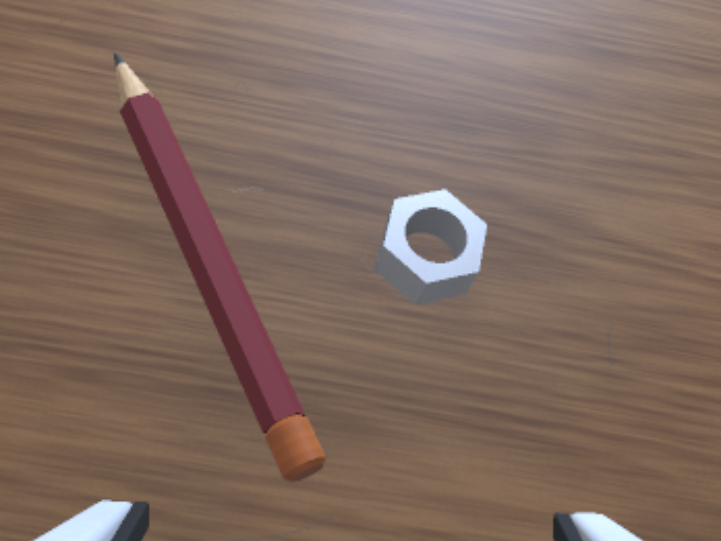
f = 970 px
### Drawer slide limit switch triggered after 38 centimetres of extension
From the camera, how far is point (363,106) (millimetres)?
About 216 mm.

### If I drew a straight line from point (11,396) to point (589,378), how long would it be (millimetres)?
Approximately 110 mm.

